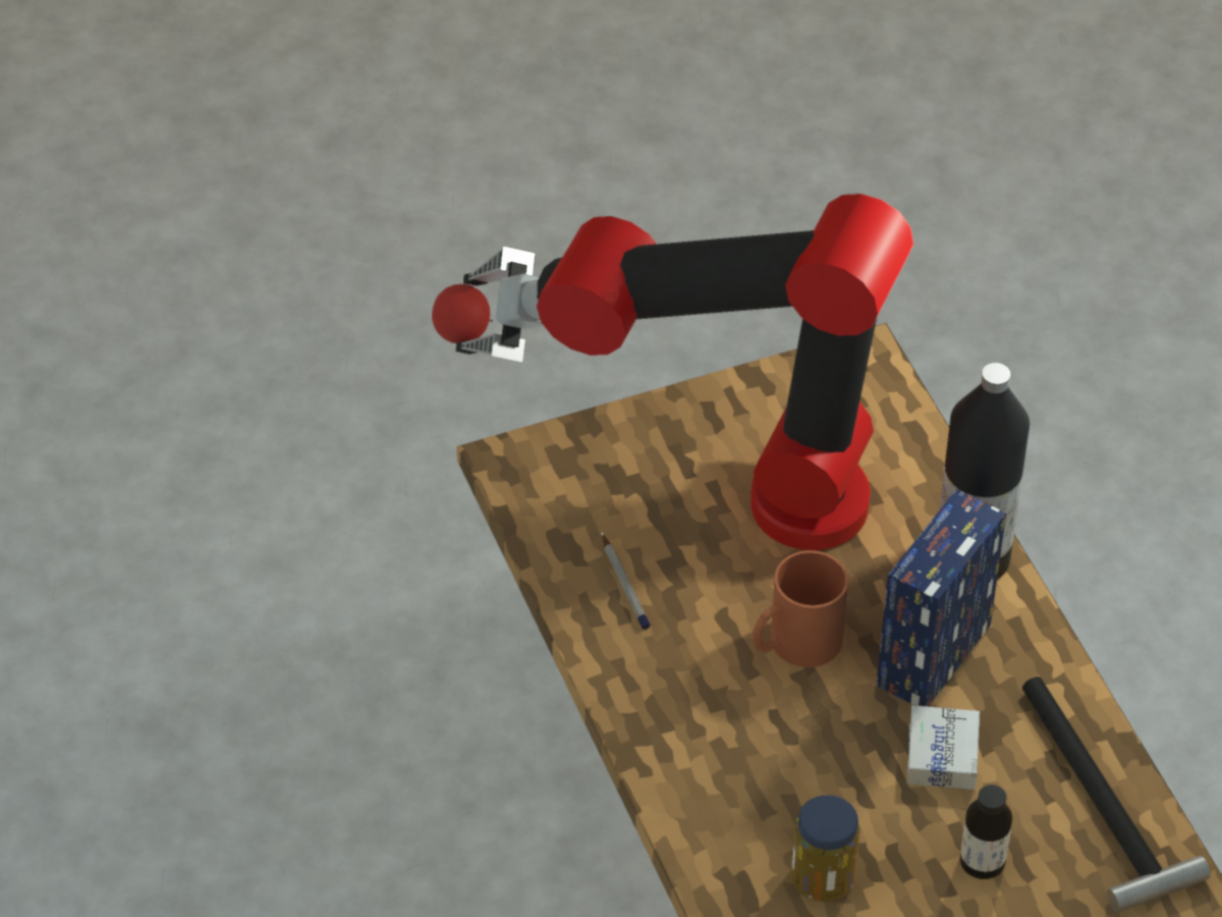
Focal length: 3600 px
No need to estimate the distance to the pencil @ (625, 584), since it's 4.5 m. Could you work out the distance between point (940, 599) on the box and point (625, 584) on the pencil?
0.46 m
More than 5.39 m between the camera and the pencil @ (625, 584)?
no
